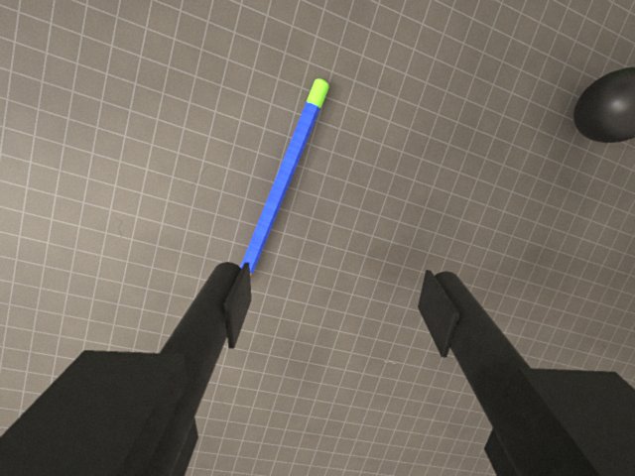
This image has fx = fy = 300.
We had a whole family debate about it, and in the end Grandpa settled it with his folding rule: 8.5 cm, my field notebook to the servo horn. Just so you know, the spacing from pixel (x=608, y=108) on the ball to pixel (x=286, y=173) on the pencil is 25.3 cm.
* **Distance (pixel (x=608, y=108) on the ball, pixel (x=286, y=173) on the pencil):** 25.3 cm
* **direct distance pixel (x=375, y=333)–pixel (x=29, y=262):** 29.6 cm
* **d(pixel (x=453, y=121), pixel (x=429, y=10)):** 8.7 cm
